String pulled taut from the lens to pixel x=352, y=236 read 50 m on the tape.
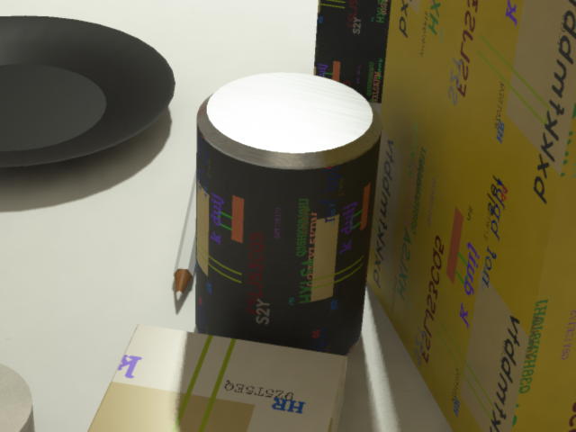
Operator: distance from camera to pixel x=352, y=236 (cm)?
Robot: It looks closer to 50 centimeters, so I'd double-check that 50 m.
